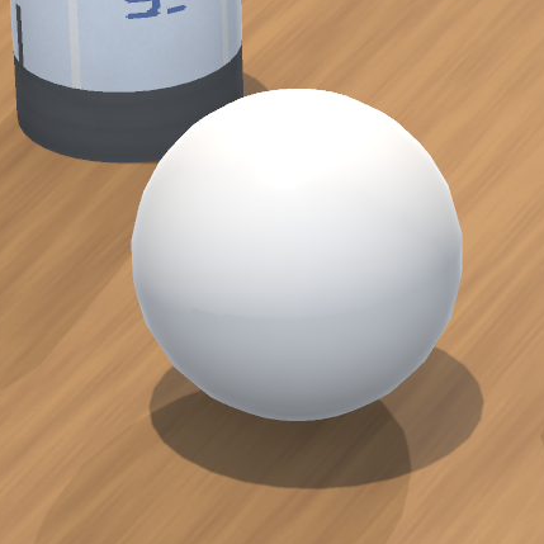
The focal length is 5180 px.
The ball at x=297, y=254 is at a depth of 85.8cm.
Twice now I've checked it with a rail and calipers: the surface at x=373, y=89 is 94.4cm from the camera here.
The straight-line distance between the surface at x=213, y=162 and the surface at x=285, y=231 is 1.8cm.
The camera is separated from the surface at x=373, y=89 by 94.4cm.
